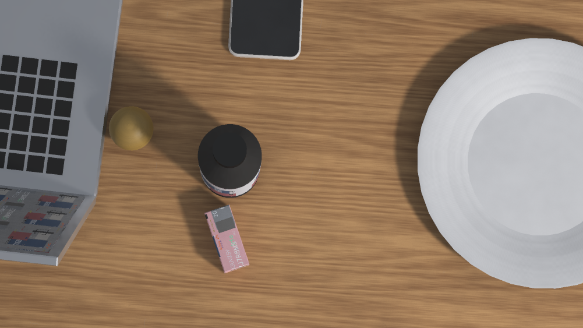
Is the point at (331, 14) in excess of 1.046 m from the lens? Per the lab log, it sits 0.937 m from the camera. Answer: No
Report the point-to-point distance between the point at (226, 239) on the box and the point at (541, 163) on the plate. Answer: 0.249 m
